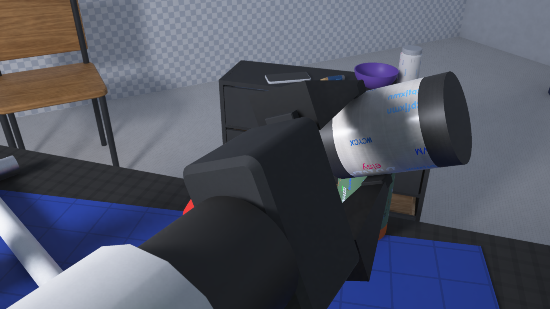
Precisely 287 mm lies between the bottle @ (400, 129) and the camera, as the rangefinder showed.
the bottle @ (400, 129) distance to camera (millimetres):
287
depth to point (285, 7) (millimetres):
3388
